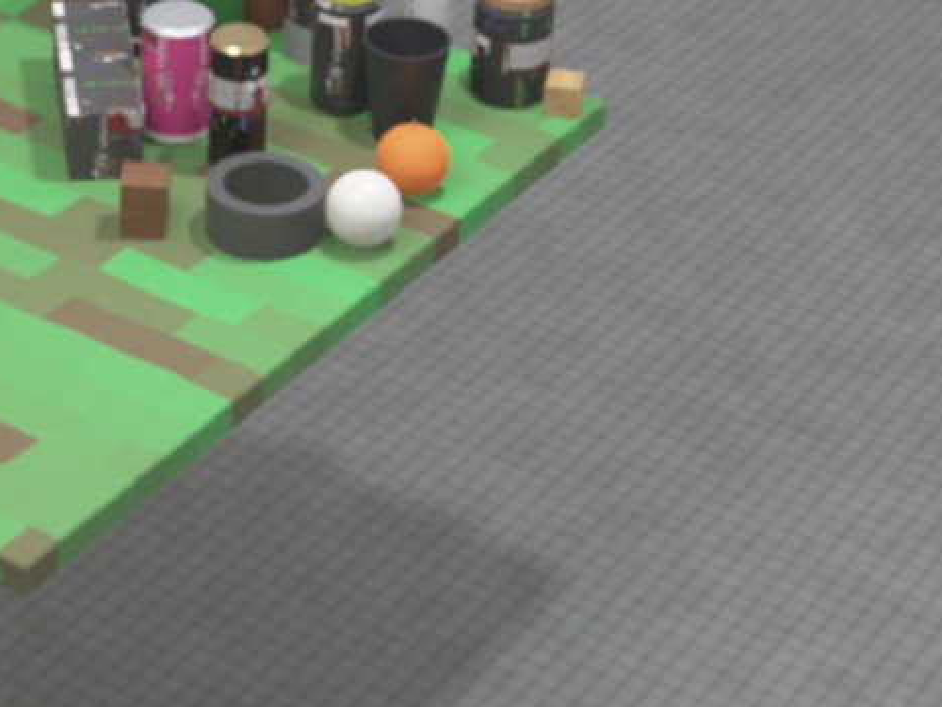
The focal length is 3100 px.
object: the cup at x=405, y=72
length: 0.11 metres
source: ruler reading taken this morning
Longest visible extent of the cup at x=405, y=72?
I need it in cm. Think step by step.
Actual size ≈ 11.0 cm (given)
No estimate is needed, so the answer is 11.0 cm.
